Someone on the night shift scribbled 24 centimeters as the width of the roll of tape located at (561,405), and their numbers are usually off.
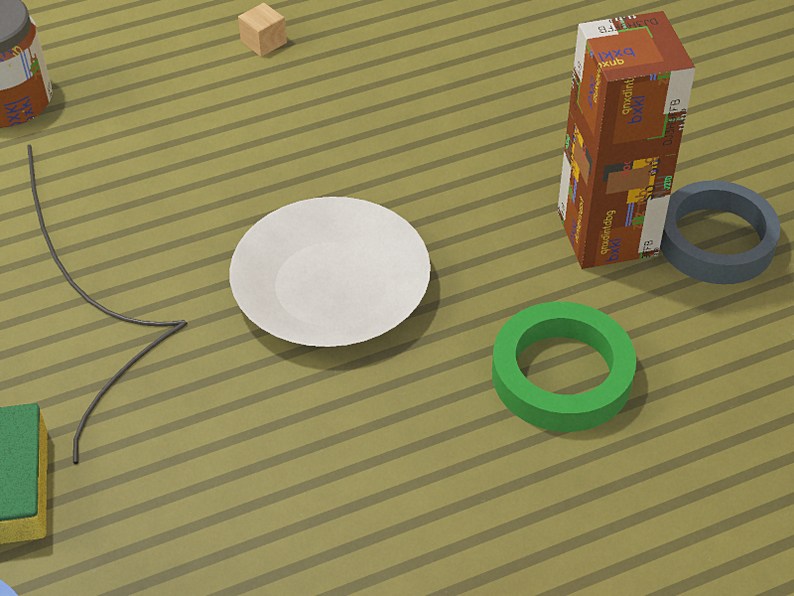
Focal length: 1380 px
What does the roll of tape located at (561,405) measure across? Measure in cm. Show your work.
Distance ≈ 106.6 cm
Endpoints: (492, 367), (635, 367)
Size in pixels = 635 − 492 = 143 px
Physical size = distance × size in pixels / focal length = 106.6 × 143 / 1380 = 11.0 cm
